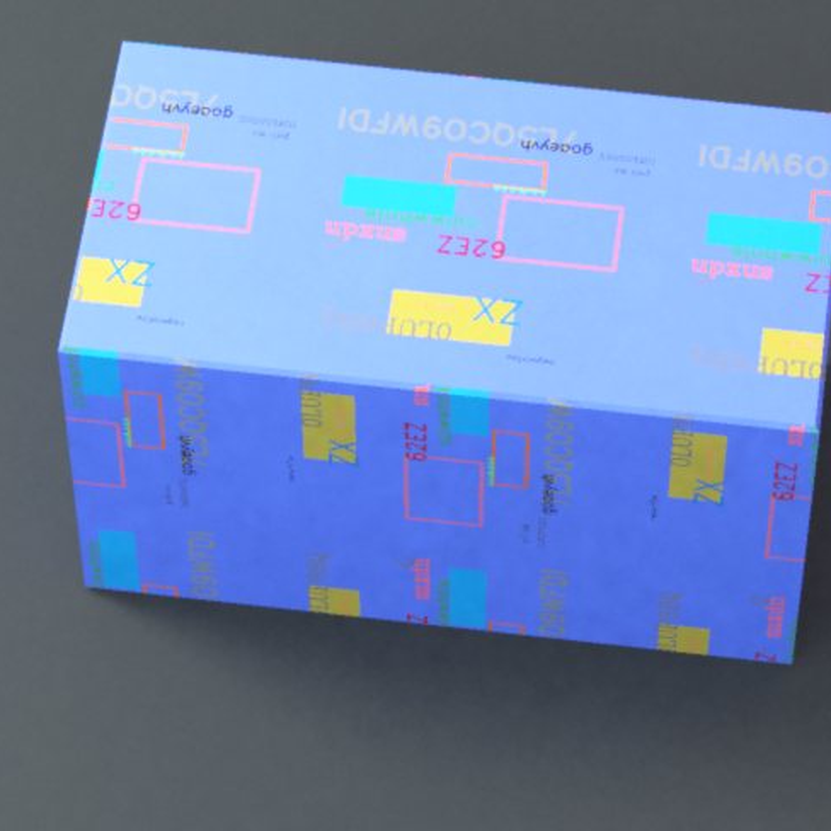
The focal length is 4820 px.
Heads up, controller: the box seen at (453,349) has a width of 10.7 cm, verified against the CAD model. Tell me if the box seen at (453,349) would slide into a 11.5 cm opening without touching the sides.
Yes.
